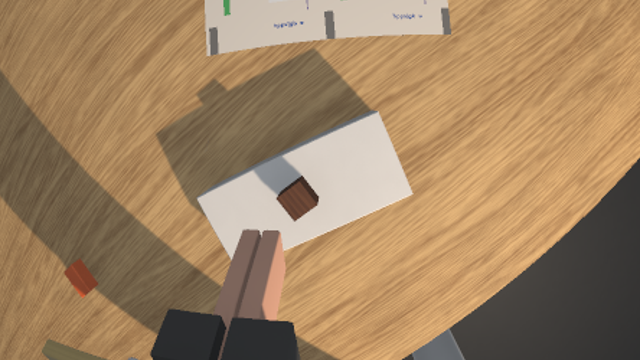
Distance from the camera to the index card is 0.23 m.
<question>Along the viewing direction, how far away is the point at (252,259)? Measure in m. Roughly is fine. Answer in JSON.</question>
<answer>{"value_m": 0.11}</answer>
